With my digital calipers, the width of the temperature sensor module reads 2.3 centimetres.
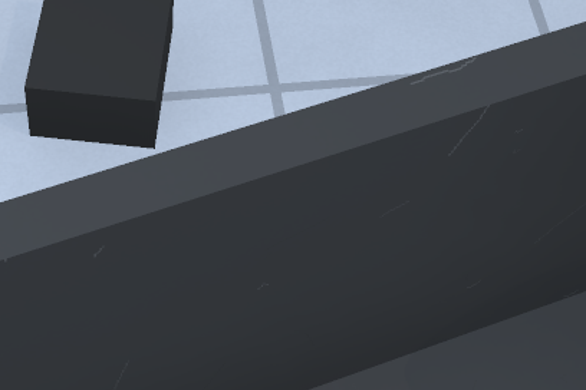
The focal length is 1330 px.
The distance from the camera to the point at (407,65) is 27.3 centimetres.
